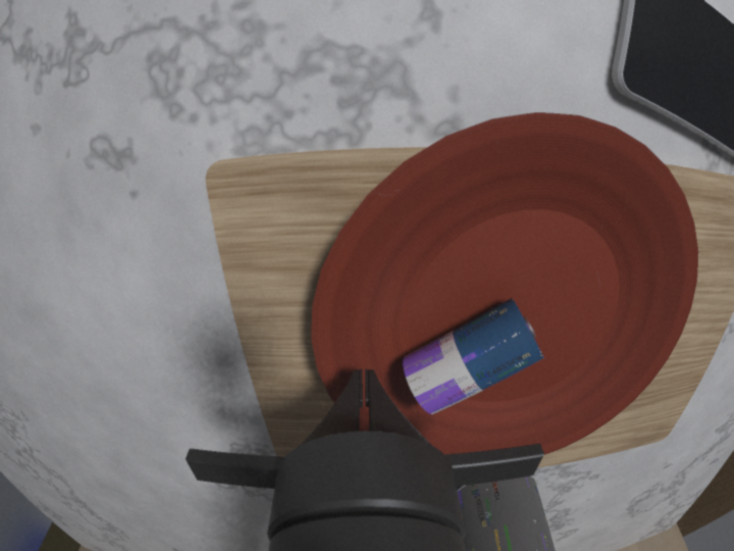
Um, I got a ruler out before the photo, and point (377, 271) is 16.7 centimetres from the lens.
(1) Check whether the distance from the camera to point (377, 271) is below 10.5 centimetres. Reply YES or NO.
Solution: NO
